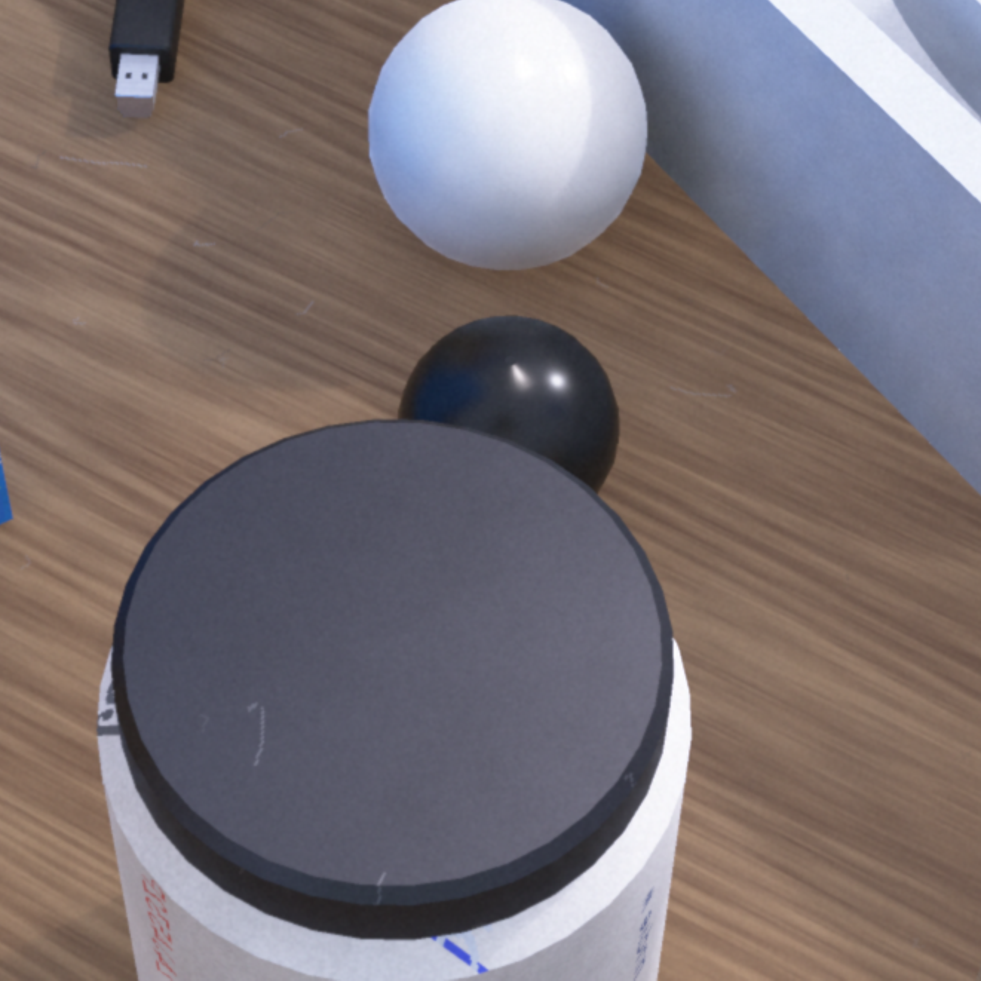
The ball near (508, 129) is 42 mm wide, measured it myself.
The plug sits 508 mm from the camera.
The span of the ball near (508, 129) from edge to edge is 42 mm.
